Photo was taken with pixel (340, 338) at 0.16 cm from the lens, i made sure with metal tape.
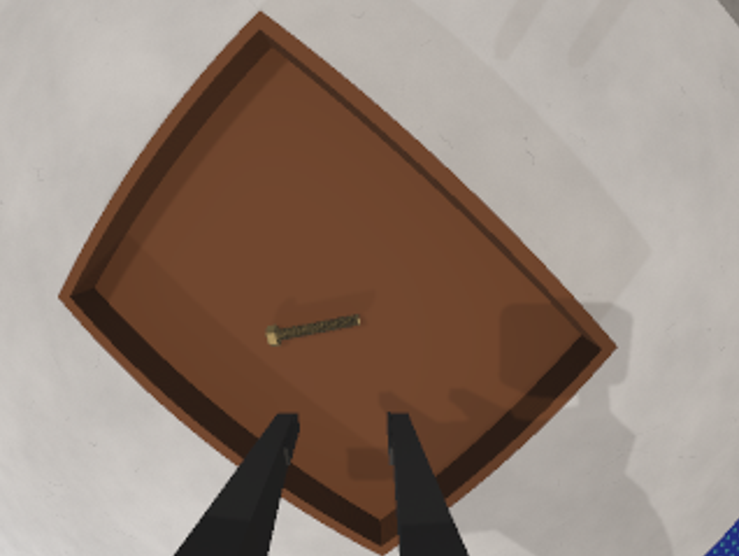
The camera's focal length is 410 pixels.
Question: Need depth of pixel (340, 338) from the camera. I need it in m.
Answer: That 0.16 cm doesn't fit this picture. I'd estimate 0.164 metres.

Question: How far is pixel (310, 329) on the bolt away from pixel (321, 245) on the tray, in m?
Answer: approx. 0.033 metres

